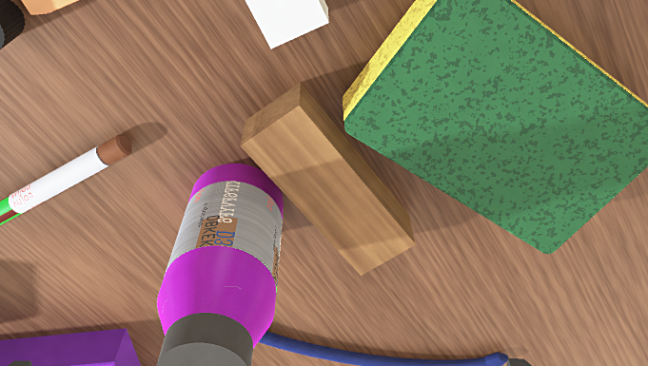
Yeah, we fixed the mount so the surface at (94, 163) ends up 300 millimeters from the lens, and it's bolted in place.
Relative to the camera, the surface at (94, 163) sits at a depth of 300 millimeters.
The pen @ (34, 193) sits 309 millimeters from the camera.
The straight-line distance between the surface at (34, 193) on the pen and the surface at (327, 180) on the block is 149 millimeters.
